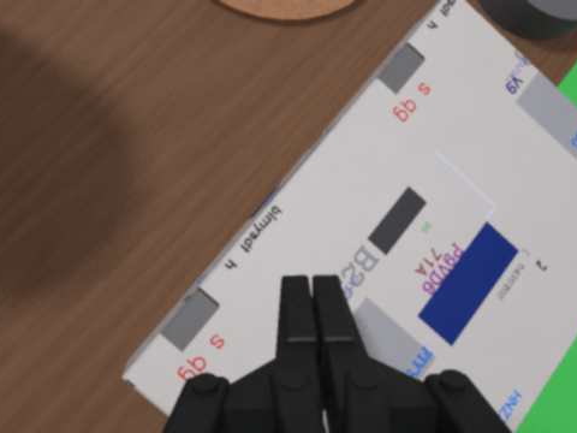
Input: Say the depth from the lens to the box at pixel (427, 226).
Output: 17.8 cm
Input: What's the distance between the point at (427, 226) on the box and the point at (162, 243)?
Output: 8.7 cm
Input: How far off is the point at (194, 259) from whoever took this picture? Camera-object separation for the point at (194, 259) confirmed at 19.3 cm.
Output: 19.3 cm
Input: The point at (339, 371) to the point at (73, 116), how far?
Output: 13.4 cm
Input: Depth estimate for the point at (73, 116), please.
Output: 18.9 cm
